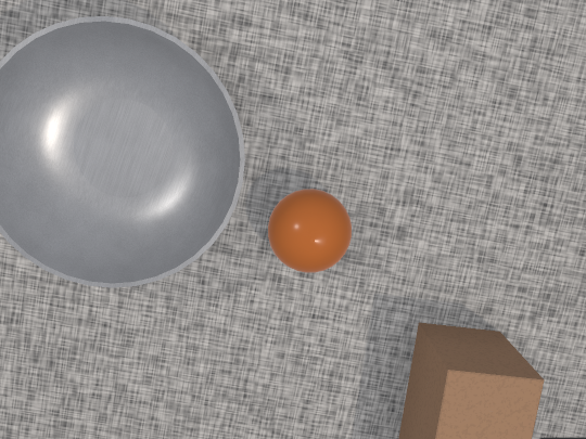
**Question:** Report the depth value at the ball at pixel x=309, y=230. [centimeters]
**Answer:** Estimated at 44.2 cm.

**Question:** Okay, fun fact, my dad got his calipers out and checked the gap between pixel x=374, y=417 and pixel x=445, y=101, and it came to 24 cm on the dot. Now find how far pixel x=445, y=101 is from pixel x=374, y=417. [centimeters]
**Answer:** It comes to 24 cm.

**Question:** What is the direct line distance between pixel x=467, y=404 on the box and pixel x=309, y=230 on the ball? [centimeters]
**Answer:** 14.6 cm

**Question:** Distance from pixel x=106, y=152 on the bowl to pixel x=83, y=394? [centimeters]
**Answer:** 18.1 cm

